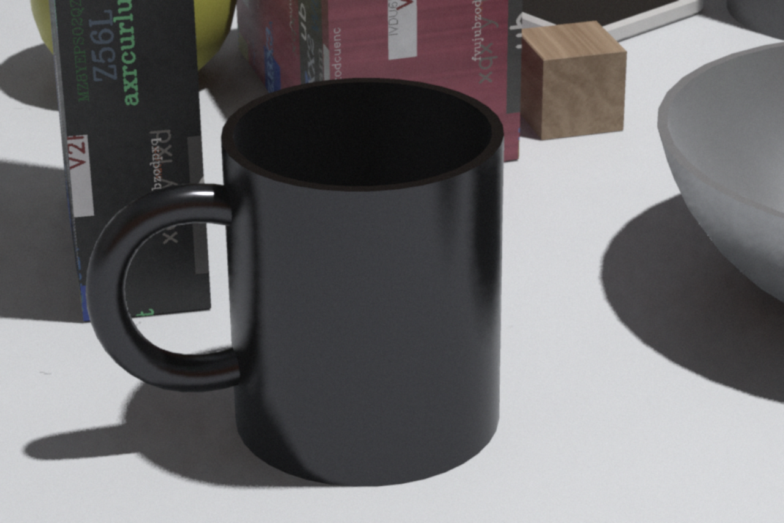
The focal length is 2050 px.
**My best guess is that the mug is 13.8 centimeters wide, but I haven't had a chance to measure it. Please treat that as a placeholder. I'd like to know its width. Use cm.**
approx. 10.4 centimeters

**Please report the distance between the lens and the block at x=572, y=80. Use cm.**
approx. 70.3 centimeters

